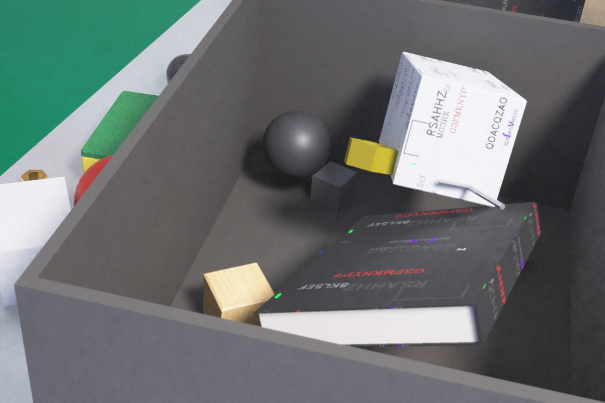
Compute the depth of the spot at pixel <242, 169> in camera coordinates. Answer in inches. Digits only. 31
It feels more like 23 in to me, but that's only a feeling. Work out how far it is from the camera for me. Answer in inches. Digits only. 31
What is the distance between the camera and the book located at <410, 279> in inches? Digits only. 19
